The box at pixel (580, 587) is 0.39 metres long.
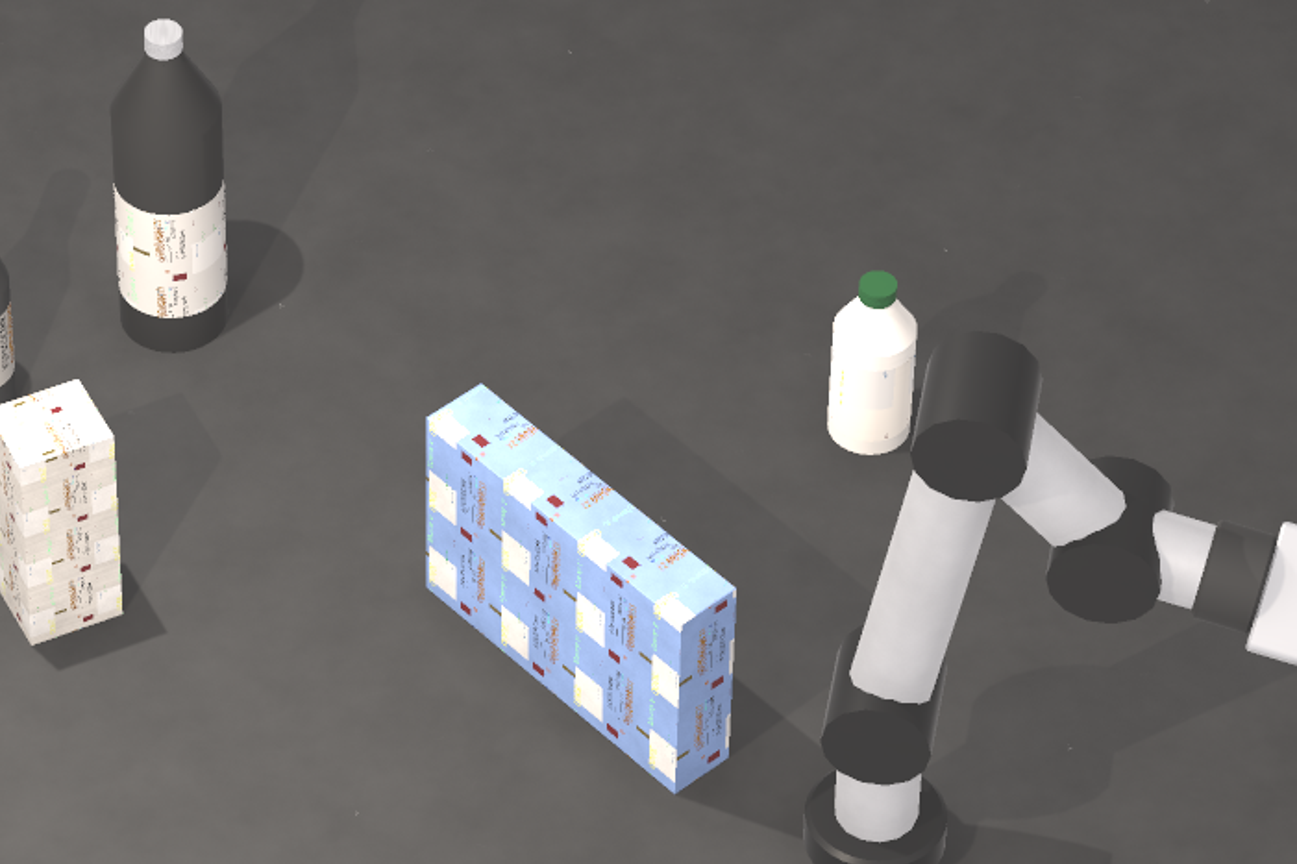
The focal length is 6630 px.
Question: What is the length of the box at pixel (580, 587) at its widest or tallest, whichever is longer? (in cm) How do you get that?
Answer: Physical span = 39.0 cm, as given
There's nothing to calculate: the length is 39.0 cm.
